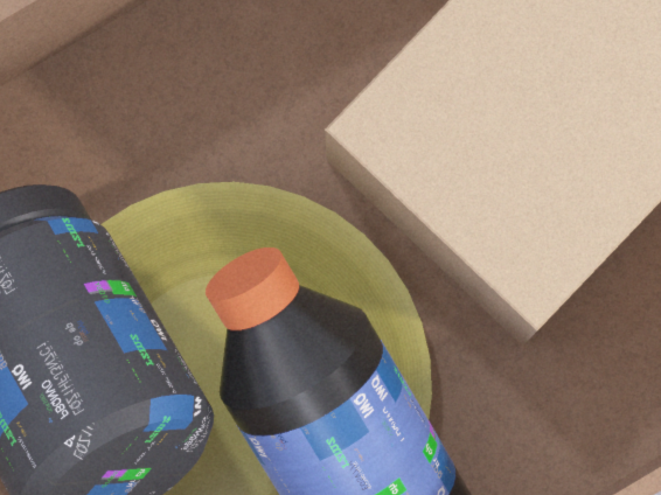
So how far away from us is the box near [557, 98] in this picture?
I'd estimate 117.1 centimeters.

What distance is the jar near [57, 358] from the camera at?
Approximately 115.3 centimeters.

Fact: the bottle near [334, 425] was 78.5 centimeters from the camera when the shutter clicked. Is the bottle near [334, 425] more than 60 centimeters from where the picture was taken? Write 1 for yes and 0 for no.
1

